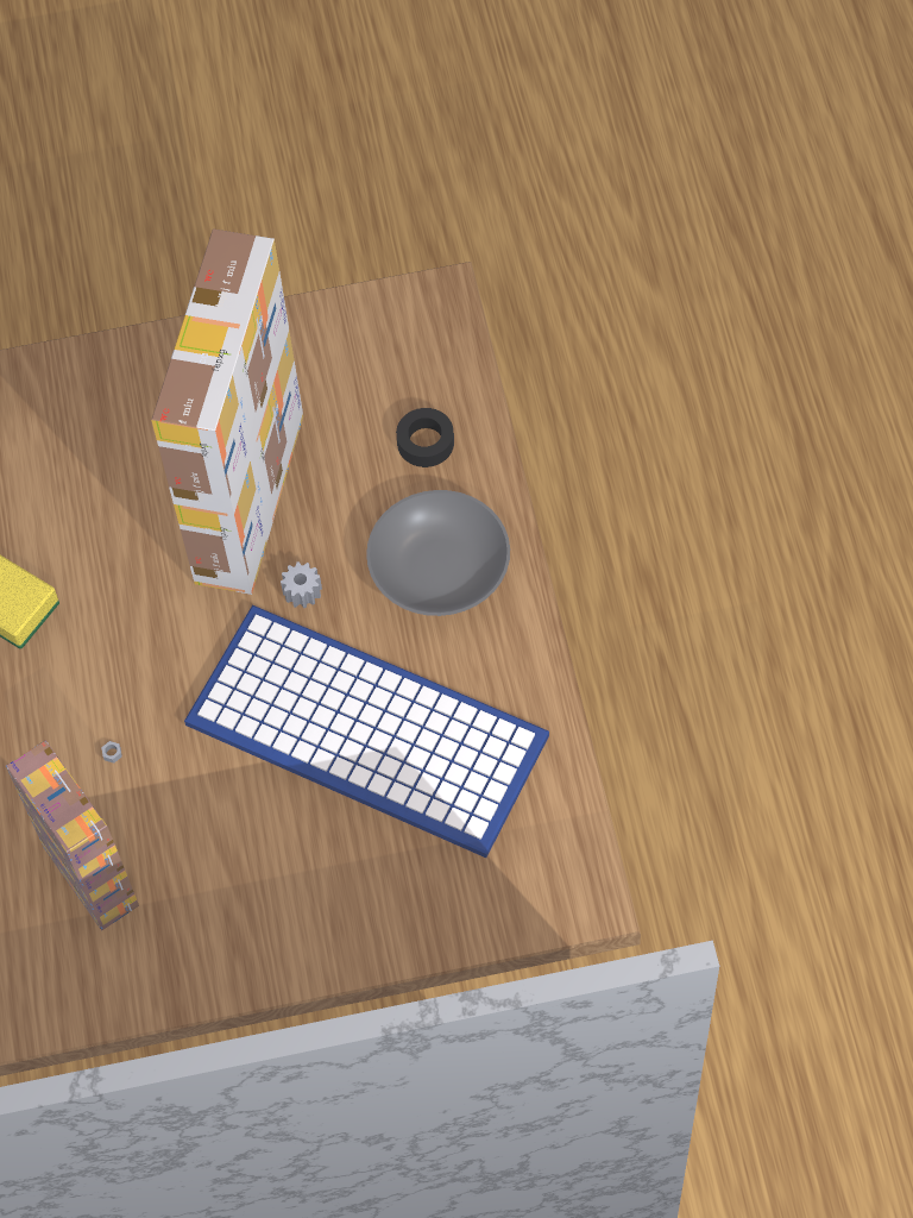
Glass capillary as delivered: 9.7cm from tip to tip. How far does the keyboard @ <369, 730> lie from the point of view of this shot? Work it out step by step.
True size: about 13.1 cm
Opposite edges: (338, 793), (394, 665)
Apparent size = sqrt((394 - 338)^2 + (793 - 665)^2) = 140 px
Focal length: about 2550 px
Depth = focal length * true size / apparent size = 2550 * 13.1 / 140 = 238.6 cm
